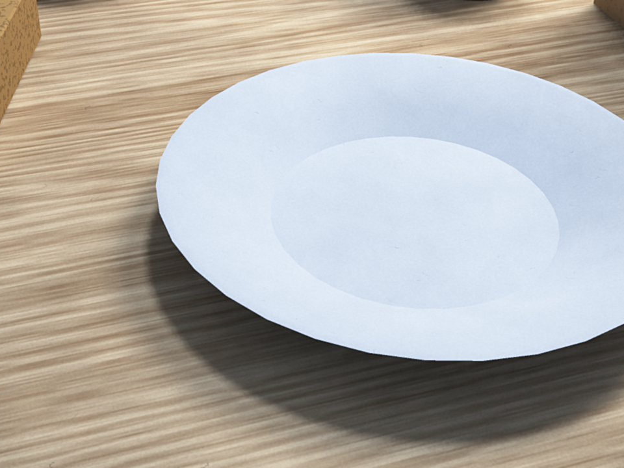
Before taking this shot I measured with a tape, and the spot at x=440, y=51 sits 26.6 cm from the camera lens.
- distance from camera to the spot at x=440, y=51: 26.6 cm.
